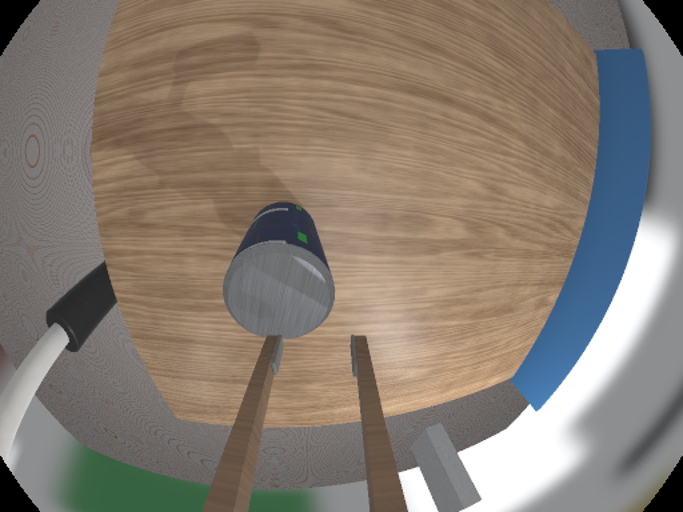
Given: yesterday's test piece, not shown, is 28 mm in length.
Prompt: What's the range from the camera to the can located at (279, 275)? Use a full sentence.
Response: Relative to the camera, the can located at (279, 275) sits at a depth of 127 mm.

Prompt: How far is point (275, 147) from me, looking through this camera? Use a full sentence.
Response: Seen from the camera, point (275, 147) lies at a depth of 208 mm.

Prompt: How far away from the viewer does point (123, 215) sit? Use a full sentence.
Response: The depth of point (123, 215) is 194 mm.

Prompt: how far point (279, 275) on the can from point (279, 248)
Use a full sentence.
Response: Measured point to point, point (279, 275) on the can and point (279, 248) are 15 mm apart.

